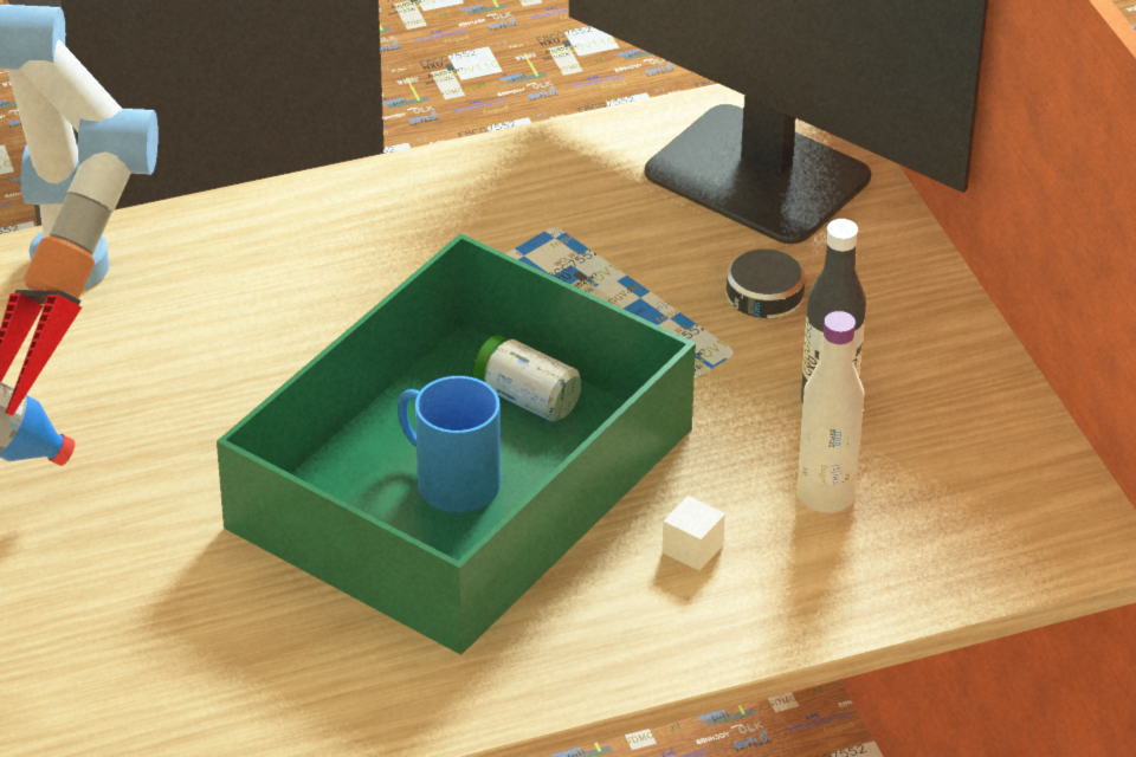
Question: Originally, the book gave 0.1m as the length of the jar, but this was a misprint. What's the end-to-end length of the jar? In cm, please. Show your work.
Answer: Depth ≈ 354.7 cm
Opposite edges: (477, 353), (575, 401)
Span in pixels = √((575 − 477)² + (401 − 353)²) = 109 px
Focal length ≈ 3410 px
Physical span = depth × span in pixels ÷ focal length = 354.7 × 109 ÷ 3410 = 11.3 cm
